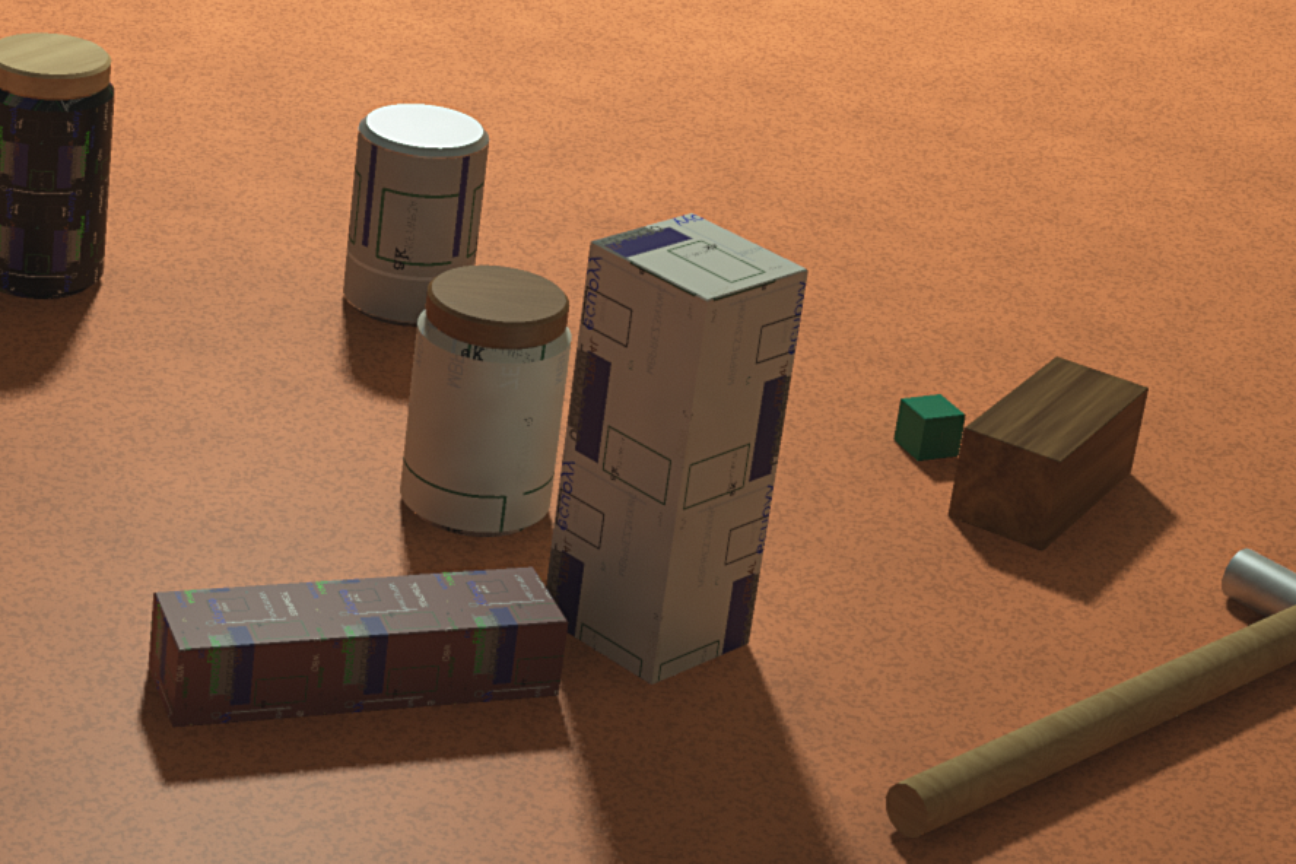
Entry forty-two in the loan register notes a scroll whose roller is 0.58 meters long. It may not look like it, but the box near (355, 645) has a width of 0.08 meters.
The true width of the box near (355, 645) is 0.08 meters.
